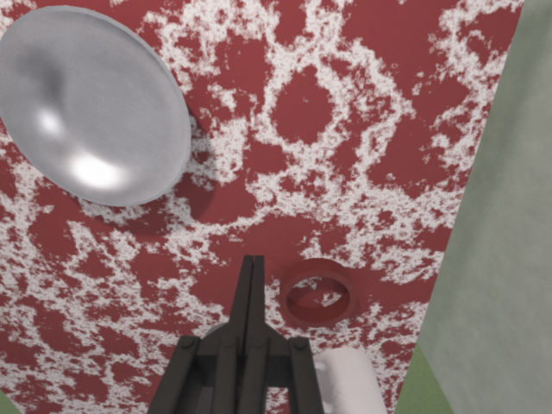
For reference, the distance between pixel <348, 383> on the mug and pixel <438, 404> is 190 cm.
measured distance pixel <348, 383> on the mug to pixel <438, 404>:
190 cm
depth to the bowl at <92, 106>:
20 cm
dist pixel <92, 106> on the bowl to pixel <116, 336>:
28 cm
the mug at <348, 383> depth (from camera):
30 cm
